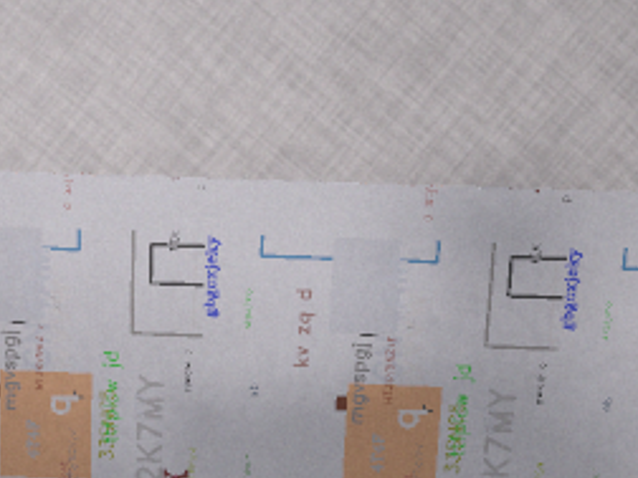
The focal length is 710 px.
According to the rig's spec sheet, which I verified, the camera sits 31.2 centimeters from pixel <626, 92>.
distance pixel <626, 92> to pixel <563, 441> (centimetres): 14.2
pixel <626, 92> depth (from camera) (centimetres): 31.2
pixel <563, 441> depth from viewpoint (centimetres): 29.5
